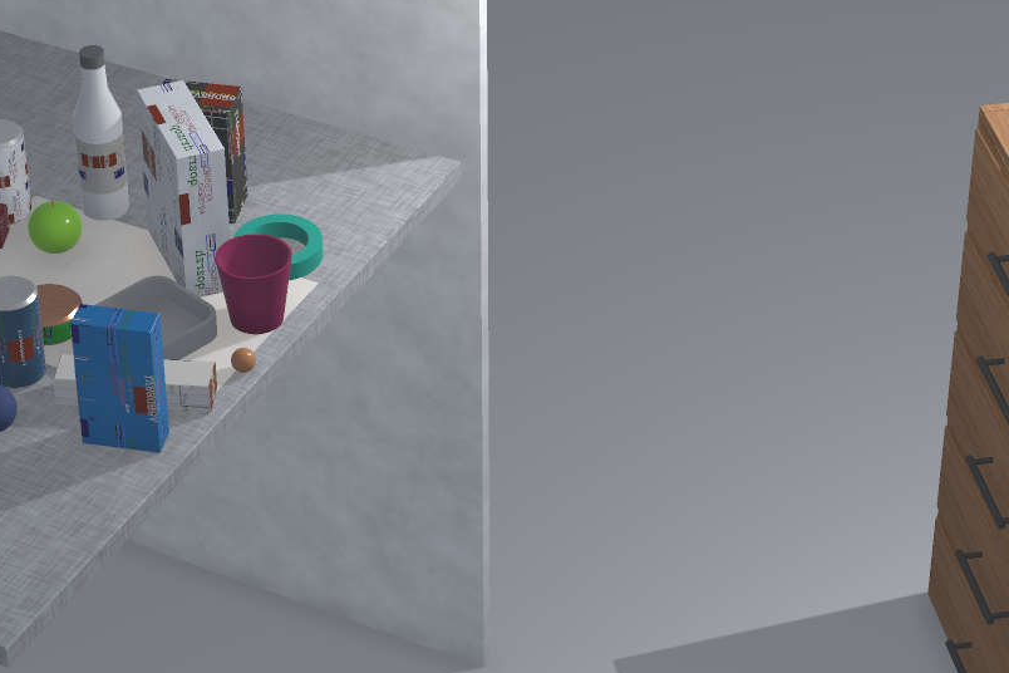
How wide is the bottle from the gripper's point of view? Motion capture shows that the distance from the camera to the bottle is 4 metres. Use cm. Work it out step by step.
Depth ≈ 400.0 cm, as given
Edge pixels: (74, 135), (122, 130)
Span in pixels = √((122 − 74)² + (135 − 130)²) = 48 px
Focal length ≈ 3200 px
True span = depth × span in pixels ÷ focal length = 400.0 × 48 ÷ 3200 = 6.0 cm
